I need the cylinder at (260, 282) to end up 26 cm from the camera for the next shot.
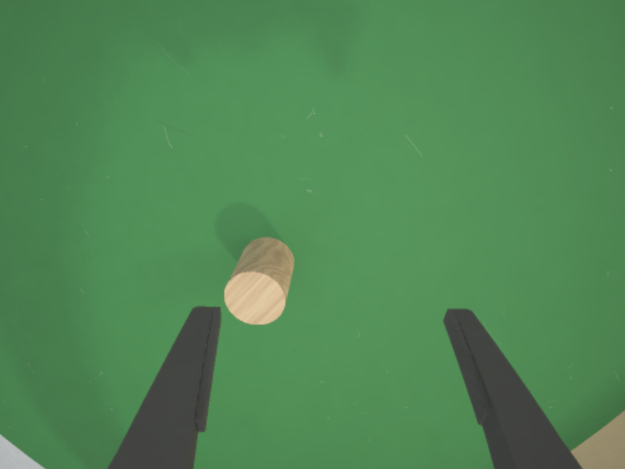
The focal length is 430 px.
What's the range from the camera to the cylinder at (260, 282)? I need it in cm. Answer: Around 23.1 cm.
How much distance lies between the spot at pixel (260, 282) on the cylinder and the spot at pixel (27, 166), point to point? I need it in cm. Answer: approx 19.8 cm
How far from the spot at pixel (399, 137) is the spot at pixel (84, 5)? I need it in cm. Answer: About 21.5 cm apart.
